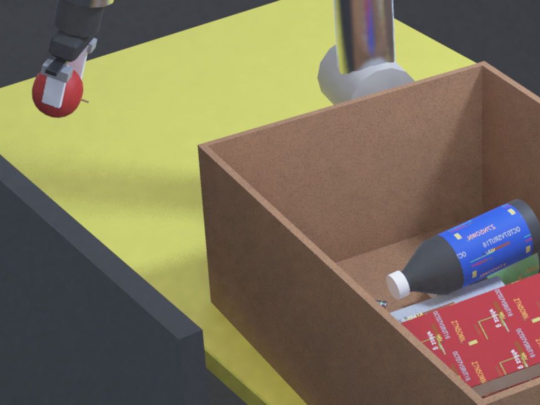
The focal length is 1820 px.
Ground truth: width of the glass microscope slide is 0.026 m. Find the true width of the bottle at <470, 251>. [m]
0.07 m

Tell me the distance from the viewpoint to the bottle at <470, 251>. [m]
2.05 m

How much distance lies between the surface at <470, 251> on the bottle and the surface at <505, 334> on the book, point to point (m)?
0.14 m

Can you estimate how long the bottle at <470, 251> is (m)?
0.19 m

